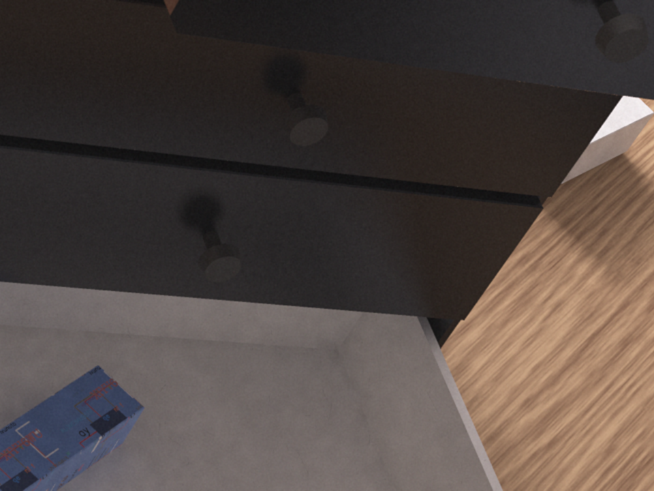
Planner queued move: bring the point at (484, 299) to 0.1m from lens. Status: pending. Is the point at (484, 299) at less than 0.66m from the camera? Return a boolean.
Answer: false
